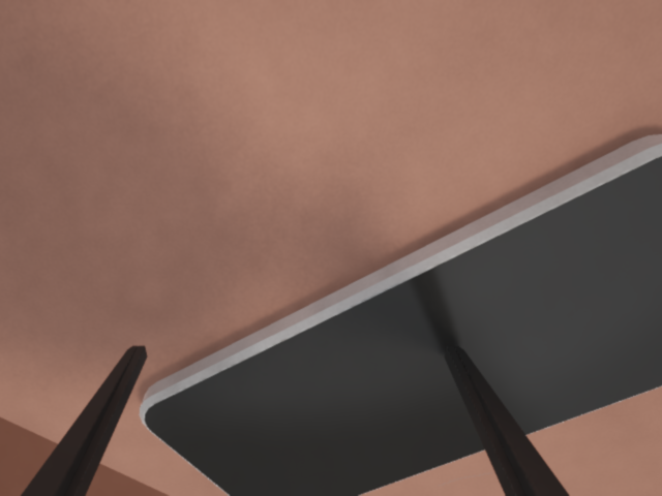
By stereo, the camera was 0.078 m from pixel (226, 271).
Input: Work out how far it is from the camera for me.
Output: Along the camera's viewing axis, pixel (226, 271) is 0.078 m out.
